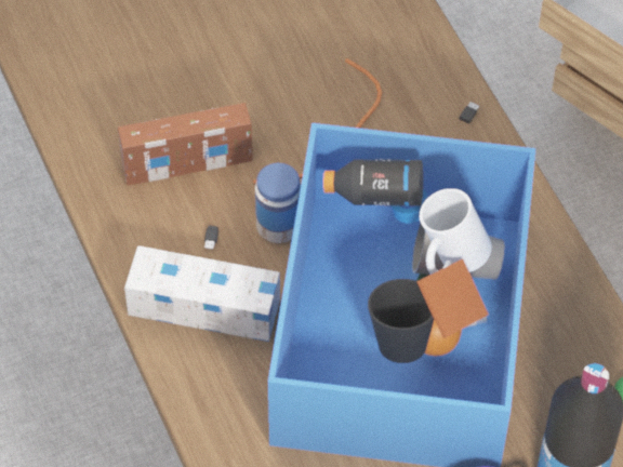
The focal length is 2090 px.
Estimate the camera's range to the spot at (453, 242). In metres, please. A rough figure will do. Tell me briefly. Around 2.7 m.
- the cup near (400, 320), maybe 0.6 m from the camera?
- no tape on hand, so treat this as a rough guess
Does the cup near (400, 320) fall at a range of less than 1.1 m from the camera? No
